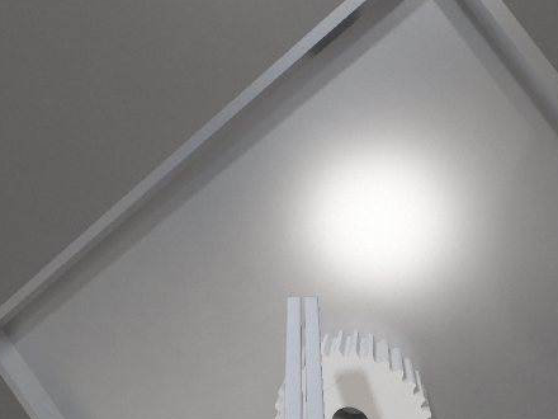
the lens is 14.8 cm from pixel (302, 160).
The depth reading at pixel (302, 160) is 14.8 cm.
